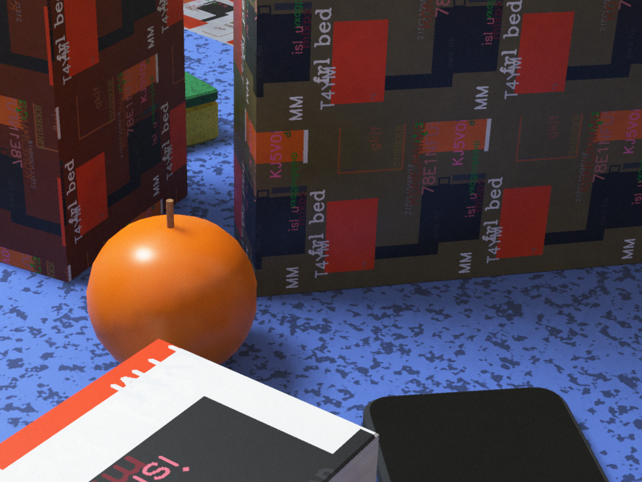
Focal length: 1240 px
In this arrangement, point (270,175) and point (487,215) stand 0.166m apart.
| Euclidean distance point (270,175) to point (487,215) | 0.166m |
